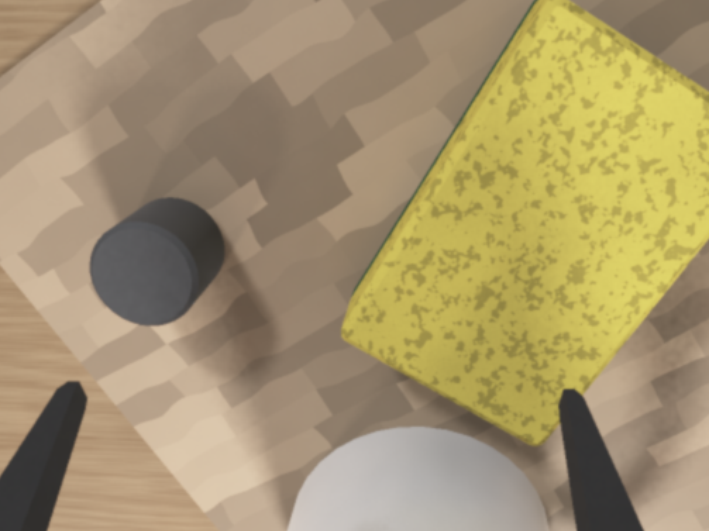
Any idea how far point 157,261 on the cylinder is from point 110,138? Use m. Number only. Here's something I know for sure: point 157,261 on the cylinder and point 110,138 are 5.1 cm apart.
0.051
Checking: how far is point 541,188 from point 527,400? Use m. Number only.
0.067
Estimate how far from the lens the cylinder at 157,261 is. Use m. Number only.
0.233
